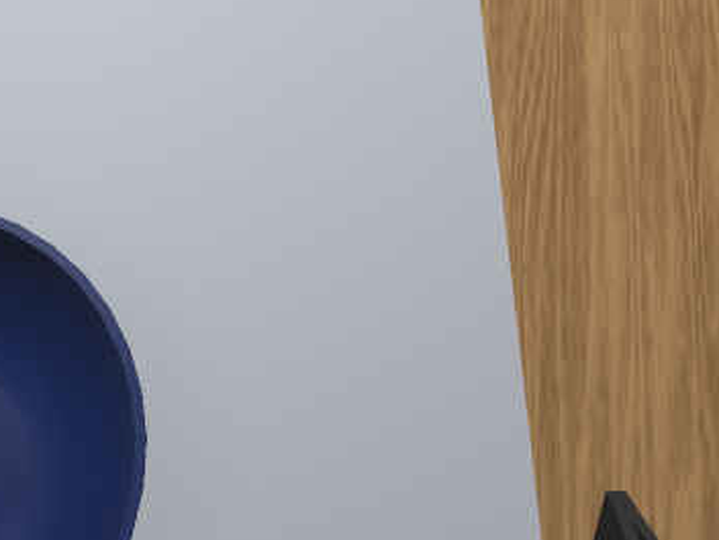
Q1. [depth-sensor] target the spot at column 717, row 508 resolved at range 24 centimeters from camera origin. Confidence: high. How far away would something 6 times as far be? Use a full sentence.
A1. That comes to 144 centimeters.

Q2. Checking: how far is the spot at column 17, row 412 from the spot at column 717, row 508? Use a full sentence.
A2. Measured point to point, the spot at column 17, row 412 and the spot at column 717, row 508 are 18 centimeters apart.

